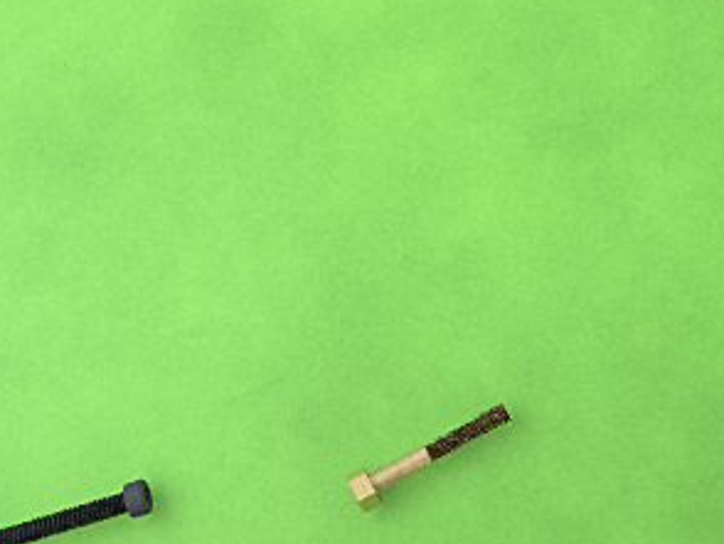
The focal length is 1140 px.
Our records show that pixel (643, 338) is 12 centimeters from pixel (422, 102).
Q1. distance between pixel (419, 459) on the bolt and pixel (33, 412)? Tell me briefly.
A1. It comes to 14.3 centimeters.

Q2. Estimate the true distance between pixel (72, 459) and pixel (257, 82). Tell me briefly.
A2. I get 15.7 centimeters.

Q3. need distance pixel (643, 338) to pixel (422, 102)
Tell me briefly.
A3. It comes to 12 centimeters.

